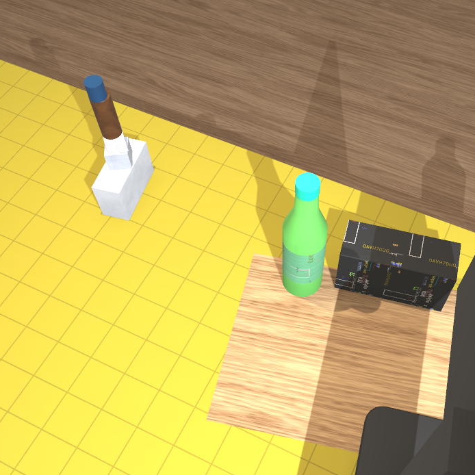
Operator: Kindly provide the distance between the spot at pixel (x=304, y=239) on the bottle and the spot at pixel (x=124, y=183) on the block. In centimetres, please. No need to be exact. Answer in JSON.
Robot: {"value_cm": 32}
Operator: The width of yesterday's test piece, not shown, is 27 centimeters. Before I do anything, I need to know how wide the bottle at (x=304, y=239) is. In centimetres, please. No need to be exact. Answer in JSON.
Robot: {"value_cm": 6}
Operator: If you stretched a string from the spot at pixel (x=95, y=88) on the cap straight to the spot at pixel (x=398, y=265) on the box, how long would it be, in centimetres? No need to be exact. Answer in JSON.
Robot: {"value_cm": 47}
